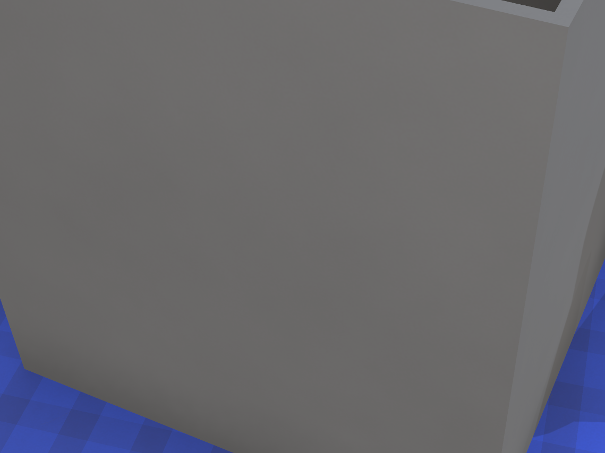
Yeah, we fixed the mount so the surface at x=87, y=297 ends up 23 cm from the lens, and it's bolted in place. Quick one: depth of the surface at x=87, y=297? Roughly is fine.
23 cm
